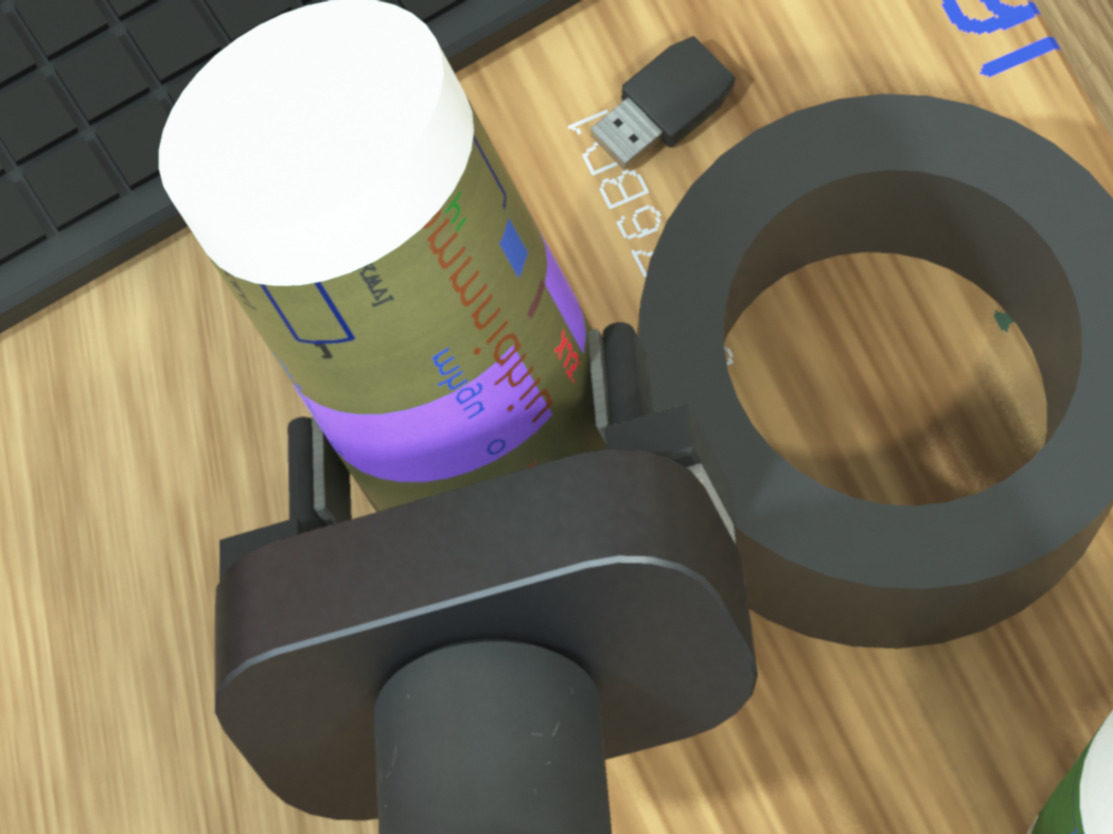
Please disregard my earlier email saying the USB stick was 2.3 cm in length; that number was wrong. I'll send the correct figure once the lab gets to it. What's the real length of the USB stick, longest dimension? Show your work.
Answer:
Depth: about 77.1 cm
Edges: (606, 150), (716, 58)
Size in the image = sqrt((716 - 606)^2 + (150 - 58)^2) = 143 px
Focal length: about 3340 px
Real size = depth * size in the image / focal length = 77.1 * 143 / 3340 = 3.3 cm
